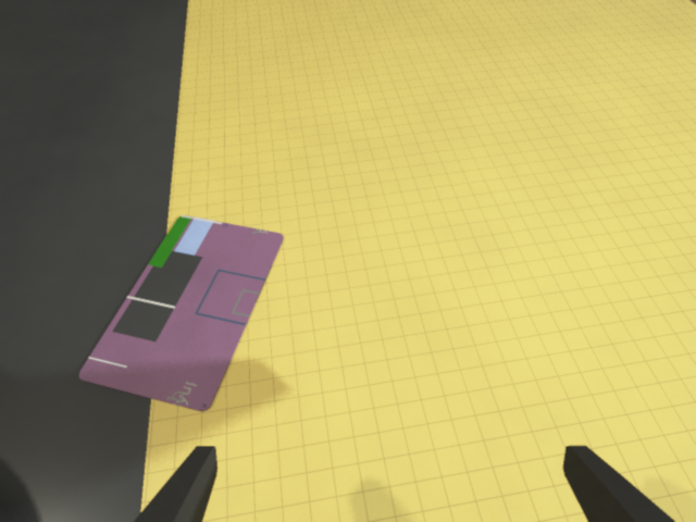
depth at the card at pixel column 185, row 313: 0.19 m
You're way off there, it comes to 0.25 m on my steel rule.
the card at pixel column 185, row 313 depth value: 0.25 m
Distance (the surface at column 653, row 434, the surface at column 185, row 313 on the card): 0.235 m
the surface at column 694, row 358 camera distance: 0.23 m
